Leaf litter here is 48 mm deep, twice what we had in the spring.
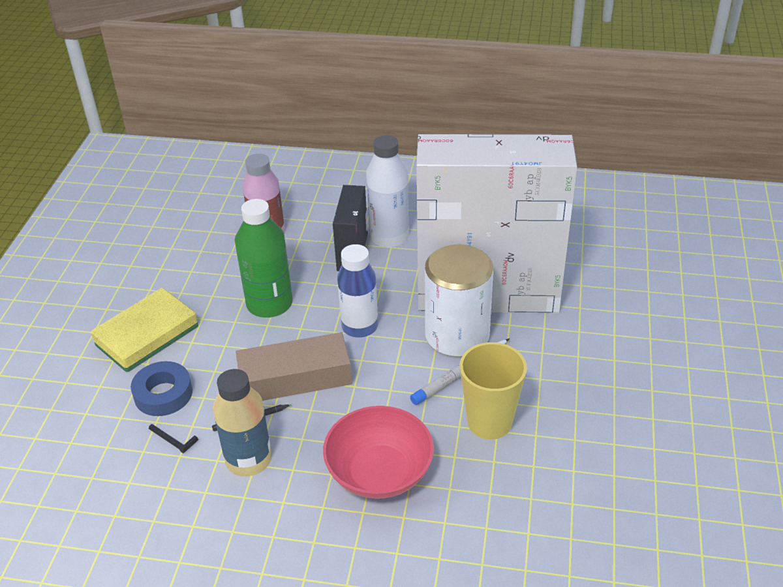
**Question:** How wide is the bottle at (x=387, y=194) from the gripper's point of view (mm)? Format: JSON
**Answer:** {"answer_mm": 49}

